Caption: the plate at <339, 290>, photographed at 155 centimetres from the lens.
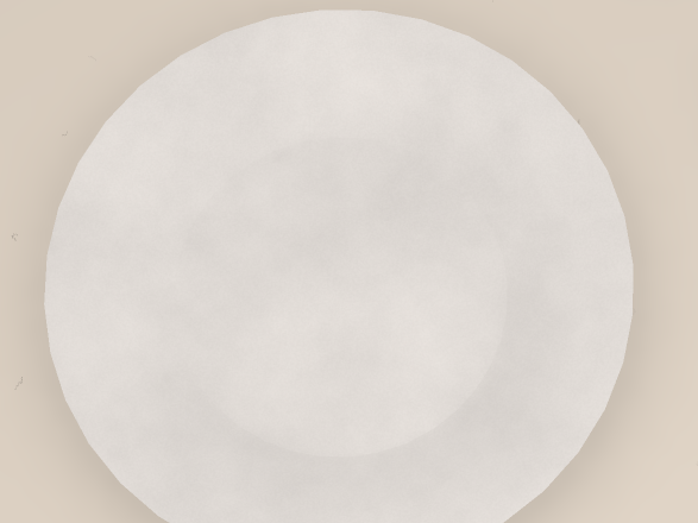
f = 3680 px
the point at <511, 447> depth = 152 centimetres.
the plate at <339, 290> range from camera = 155 centimetres.
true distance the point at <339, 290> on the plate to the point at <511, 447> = 10 centimetres.
